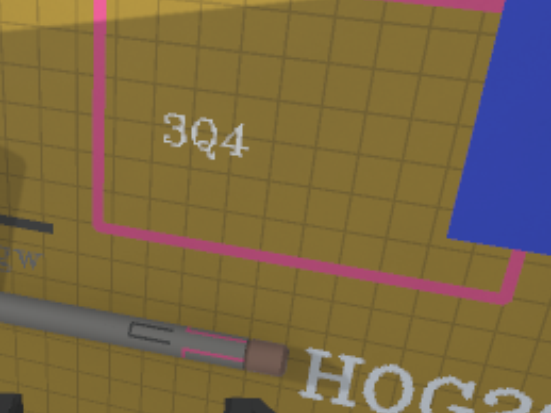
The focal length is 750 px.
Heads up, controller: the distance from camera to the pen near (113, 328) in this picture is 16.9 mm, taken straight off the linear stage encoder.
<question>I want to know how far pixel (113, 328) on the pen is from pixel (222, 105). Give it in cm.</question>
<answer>5.8 cm.</answer>
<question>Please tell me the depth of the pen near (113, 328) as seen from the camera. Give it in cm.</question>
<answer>Roughly 16.9 cm. The 16.9 mm figure must have the wrong number or unit.</answer>
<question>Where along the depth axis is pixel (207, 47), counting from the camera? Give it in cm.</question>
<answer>14.8 cm.</answer>
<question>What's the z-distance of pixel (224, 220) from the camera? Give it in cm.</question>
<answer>16.2 cm.</answer>
